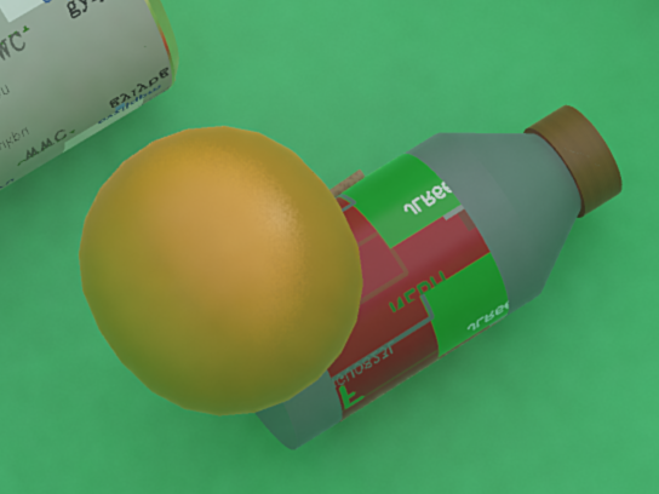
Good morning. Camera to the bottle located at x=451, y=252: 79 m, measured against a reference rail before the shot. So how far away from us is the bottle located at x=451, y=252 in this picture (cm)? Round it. That 79 m doesn't fit this picture. I'd estimate 79 centimetres.
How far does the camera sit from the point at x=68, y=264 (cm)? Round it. 84 centimetres
